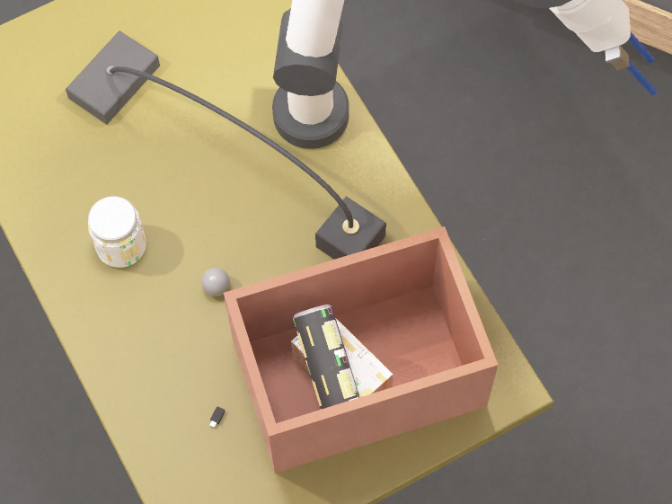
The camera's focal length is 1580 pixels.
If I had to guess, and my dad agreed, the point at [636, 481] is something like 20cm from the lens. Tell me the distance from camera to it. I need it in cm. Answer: 288
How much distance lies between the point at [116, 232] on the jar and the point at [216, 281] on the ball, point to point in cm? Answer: 15
